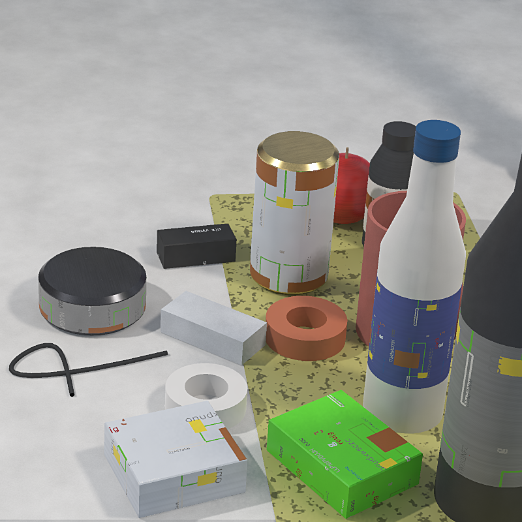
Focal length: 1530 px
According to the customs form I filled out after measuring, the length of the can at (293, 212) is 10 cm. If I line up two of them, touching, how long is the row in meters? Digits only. 0.2
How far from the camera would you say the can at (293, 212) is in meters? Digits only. 0.916
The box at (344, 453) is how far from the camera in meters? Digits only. 0.784
